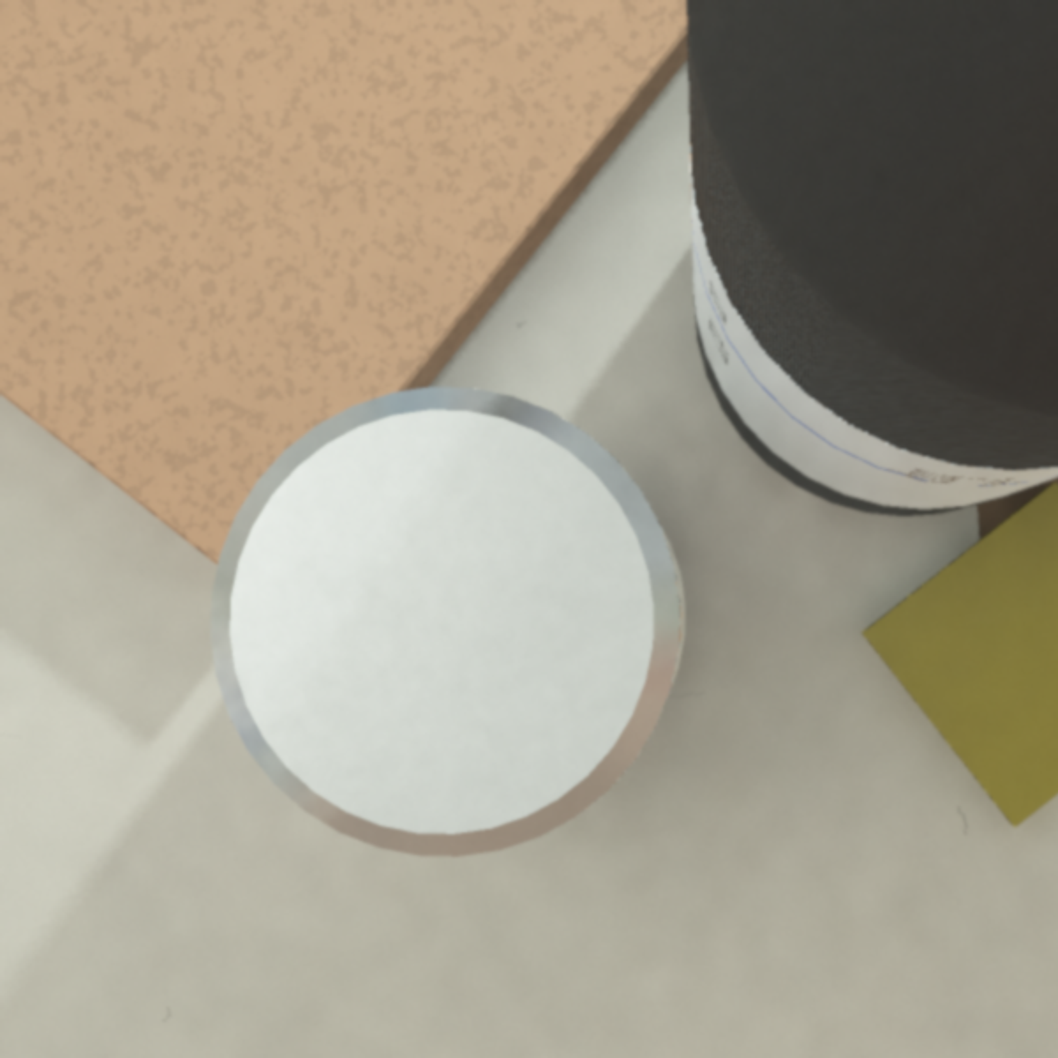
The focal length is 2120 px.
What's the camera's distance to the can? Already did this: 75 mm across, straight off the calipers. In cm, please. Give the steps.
Actual size: about 7.5 cm (given)
Edges: (228, 534), (661, 708)
Size in the image = sqrt((661 - 228)^2 + (708 - 534)^2) = 467 px
Distance = focal length * actual size / size in the image = 2120 * 7.5 / 467 = 34.0 cm
